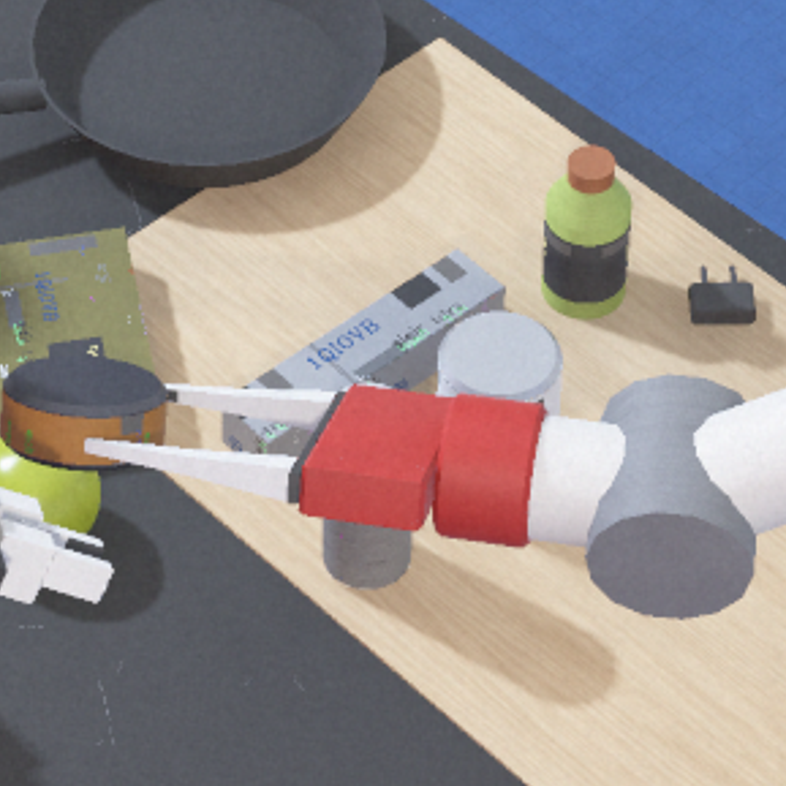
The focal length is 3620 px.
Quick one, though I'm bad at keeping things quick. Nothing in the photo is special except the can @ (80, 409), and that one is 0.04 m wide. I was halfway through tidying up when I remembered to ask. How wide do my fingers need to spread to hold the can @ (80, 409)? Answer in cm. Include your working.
Real span: about 4.0 cm (as stated)
Answer: 4.0 cm
